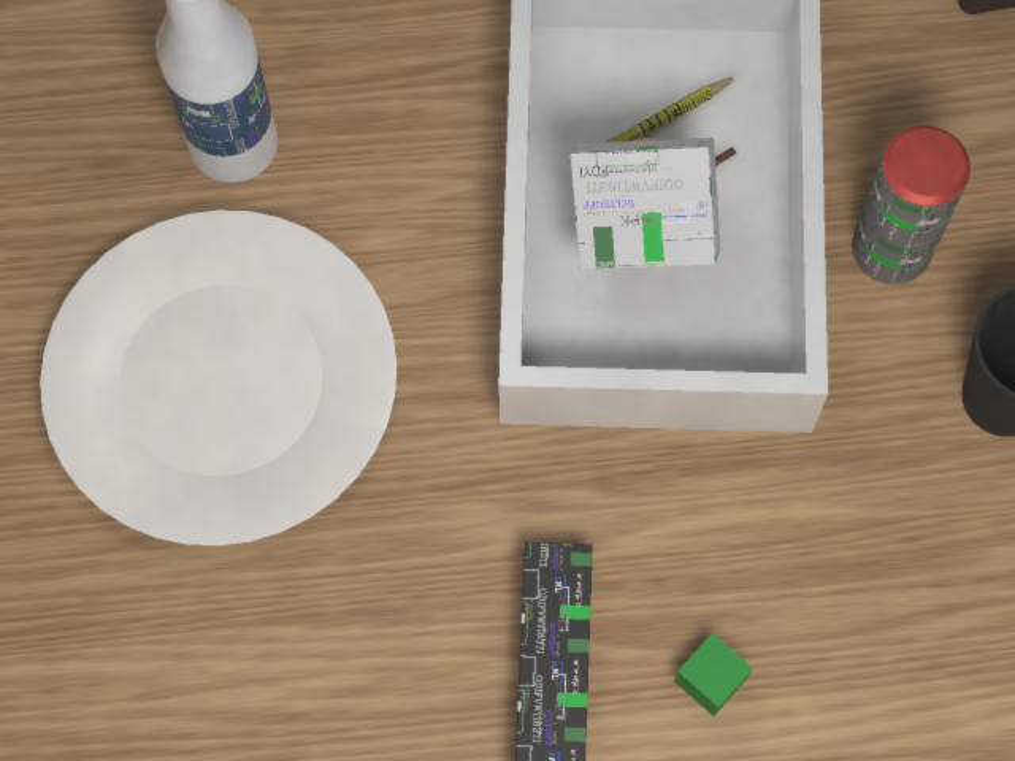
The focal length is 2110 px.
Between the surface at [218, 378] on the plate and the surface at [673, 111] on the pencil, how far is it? 0.35 m
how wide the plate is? 0.23 m
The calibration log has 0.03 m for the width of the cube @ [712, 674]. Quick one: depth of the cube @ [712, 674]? 1.16 m
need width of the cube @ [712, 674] 0.03 m
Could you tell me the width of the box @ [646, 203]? 0.08 m
